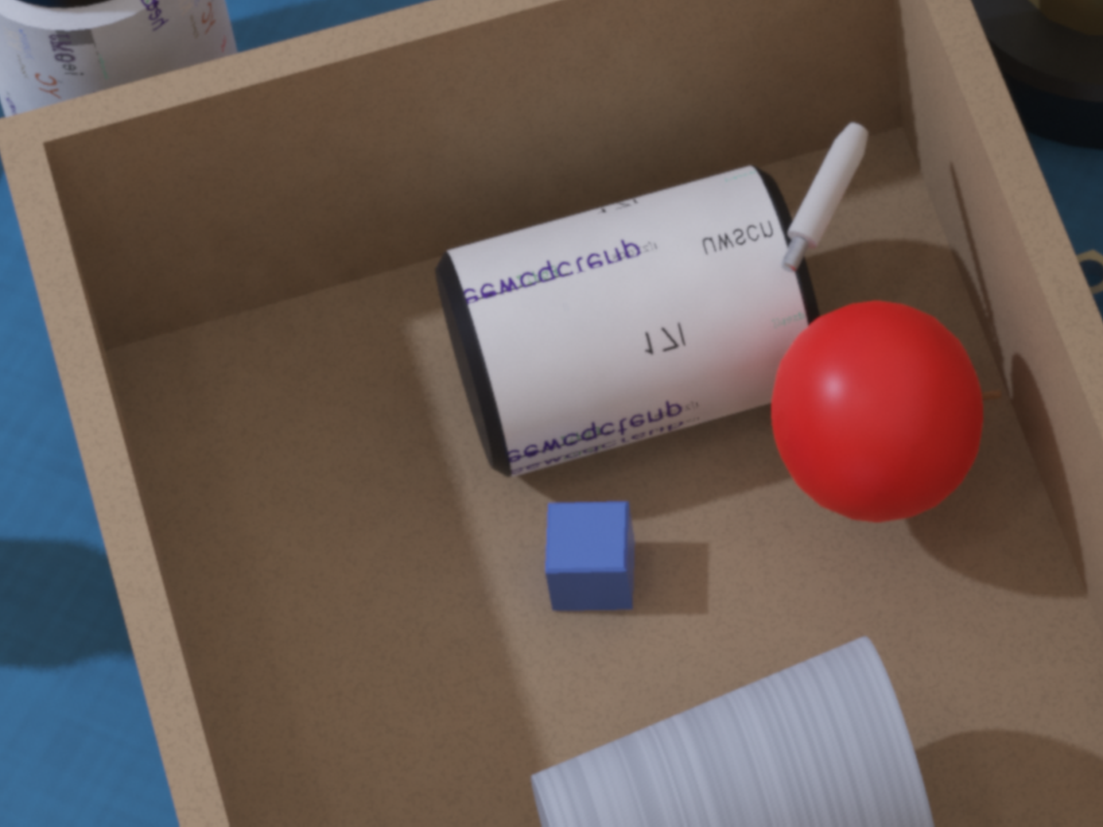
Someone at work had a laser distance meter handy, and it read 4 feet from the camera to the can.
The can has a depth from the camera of 4 feet.
